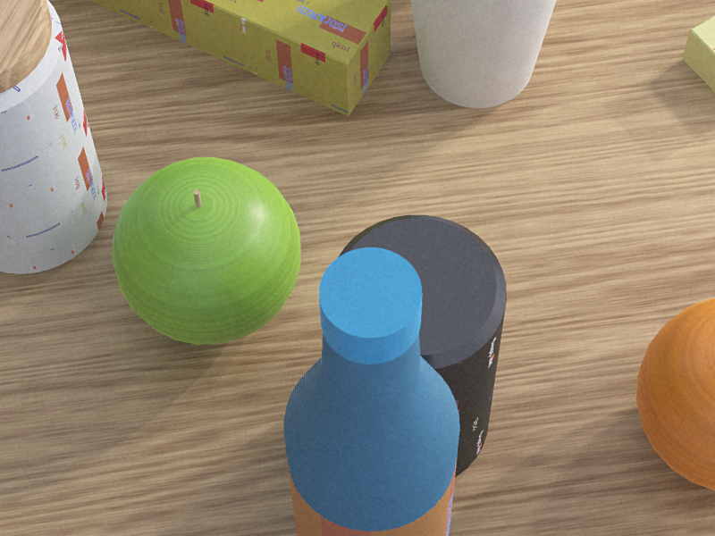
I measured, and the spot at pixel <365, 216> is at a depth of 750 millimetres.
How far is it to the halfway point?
375 millimetres
